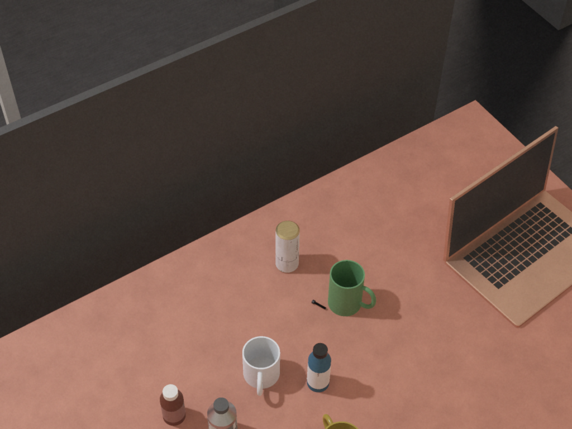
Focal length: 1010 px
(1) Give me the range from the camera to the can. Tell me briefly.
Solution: Roughly 2.22m.
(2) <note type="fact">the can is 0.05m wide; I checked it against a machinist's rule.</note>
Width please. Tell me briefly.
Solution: 0.05m wide.
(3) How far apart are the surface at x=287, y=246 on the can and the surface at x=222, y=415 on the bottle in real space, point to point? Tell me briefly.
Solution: It comes to 0.41m.
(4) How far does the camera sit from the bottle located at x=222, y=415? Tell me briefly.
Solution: The depth is 1.89m.
